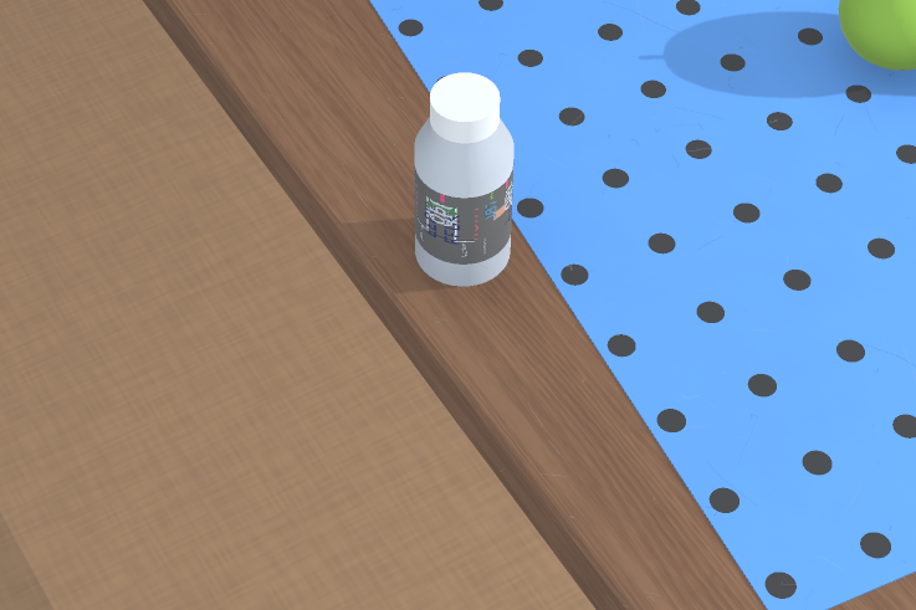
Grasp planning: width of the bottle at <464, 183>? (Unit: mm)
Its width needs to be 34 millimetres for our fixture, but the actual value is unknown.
approximately 42 millimetres

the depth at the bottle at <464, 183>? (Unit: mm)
approximately 997 millimetres

